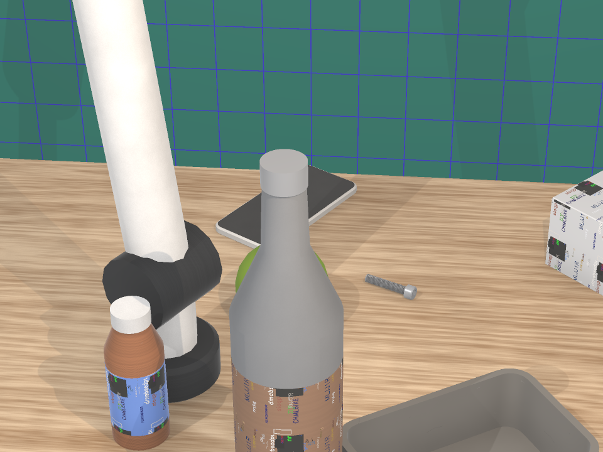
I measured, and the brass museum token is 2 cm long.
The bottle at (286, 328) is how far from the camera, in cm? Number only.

92

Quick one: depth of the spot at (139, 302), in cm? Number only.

107

